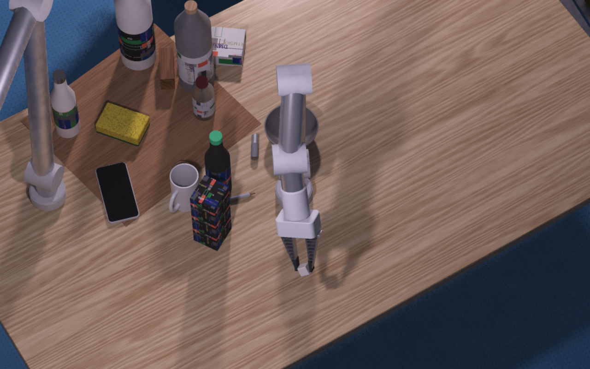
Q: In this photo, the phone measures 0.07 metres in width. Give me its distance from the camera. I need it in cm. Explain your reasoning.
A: Real size ≈ 7.0 cm (as stated)
Edges: (102, 196), (132, 188)
Size in the image = √((132 - 102)² + (196 - 188)²) = 31 px
Focal length ≈ 2150 px
Distance = focal length · real size / size in the image = 2150 · 7.0 / 31 = 485.5 cm
